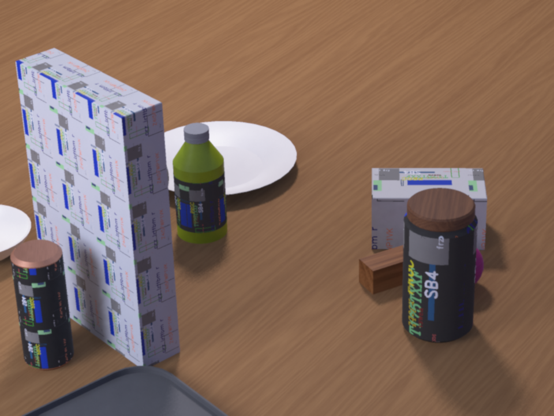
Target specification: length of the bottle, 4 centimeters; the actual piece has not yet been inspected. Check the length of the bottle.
15 centimeters
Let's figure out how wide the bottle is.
6 centimeters
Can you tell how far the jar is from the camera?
153 centimeters
